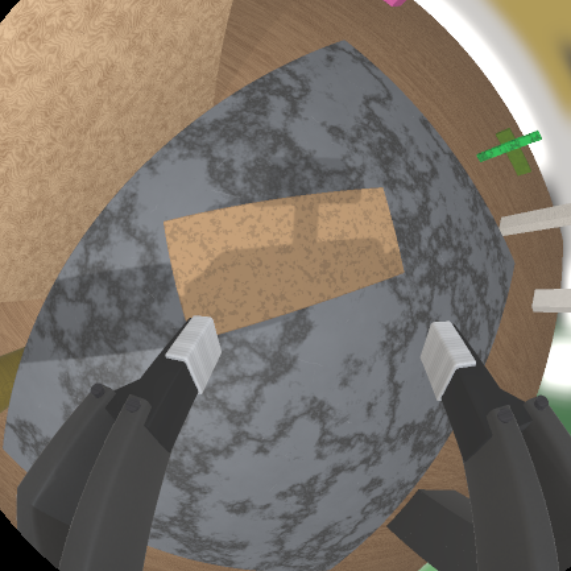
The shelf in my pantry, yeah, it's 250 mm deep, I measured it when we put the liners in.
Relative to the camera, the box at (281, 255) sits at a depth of 170 mm.
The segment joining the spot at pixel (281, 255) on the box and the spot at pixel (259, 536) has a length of 446 mm.
